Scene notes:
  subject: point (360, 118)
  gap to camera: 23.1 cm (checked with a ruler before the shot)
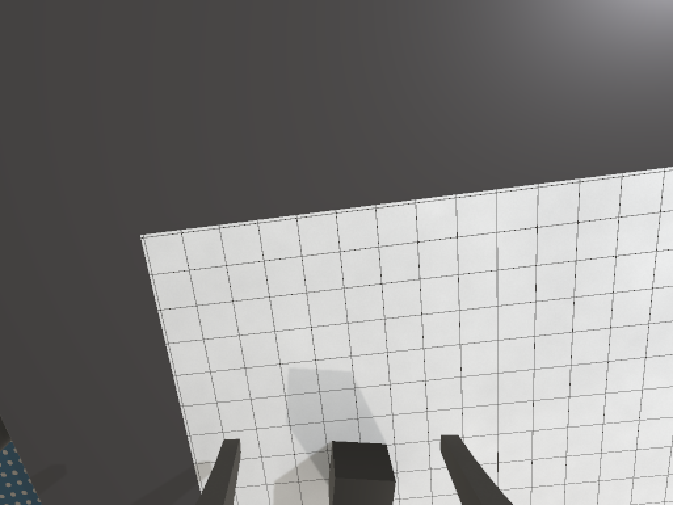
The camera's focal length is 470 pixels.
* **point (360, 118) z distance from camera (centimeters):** 23.1
